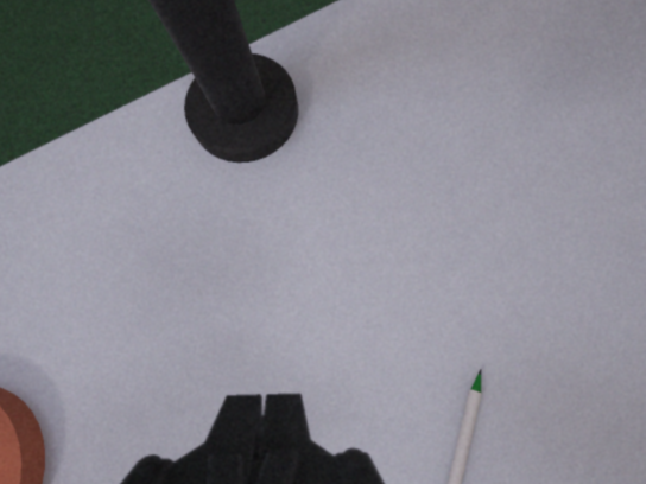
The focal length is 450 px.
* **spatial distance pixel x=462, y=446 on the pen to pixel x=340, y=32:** 33 centimetres.
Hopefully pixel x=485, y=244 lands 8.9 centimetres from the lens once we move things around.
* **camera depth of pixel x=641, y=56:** 36 centimetres.
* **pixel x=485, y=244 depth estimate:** 33.2 centimetres.
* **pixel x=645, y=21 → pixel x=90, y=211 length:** 47.3 centimetres.
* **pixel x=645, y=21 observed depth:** 36.7 centimetres.
